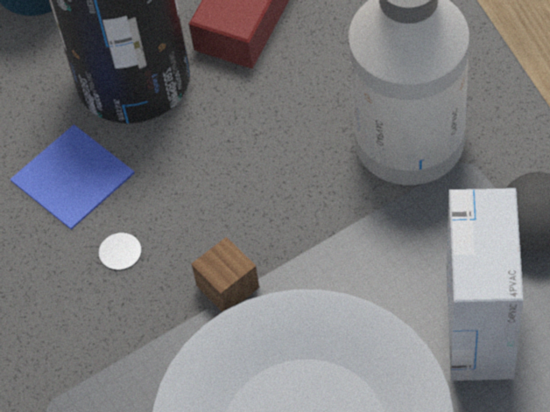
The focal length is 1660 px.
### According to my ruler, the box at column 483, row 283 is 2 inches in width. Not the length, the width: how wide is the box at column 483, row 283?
2 inches

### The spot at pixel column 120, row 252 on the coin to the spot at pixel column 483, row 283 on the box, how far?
11.8 inches

